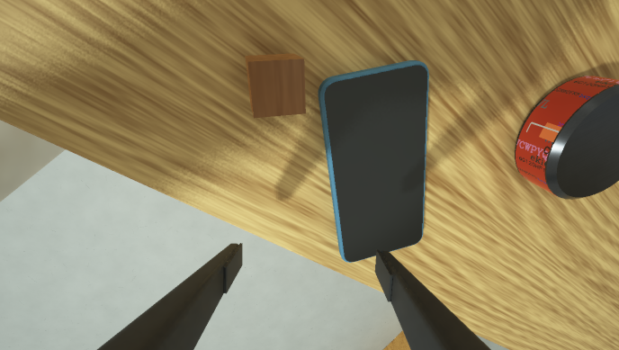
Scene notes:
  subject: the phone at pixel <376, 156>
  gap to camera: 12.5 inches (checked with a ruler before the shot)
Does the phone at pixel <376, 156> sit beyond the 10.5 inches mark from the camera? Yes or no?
yes
